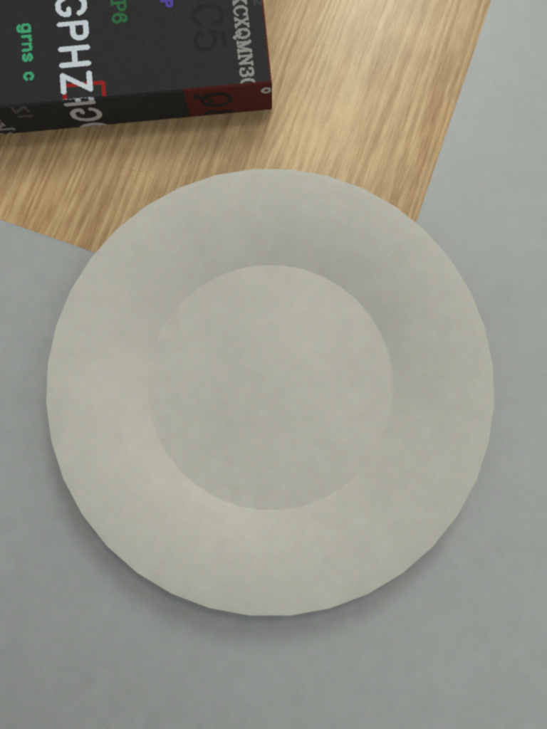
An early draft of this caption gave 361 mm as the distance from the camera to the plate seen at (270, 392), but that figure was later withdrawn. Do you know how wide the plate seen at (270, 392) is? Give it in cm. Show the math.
Distance ≈ 25.2 cm
Opposite edges: (46, 392), (493, 392)
Size in pixels = 493 - 46 = 447 px
Focal length ≈ 540 px
Actual size = distance · size in pixels / focal length = 25.2 · 447 / 540 = 20.9 cm
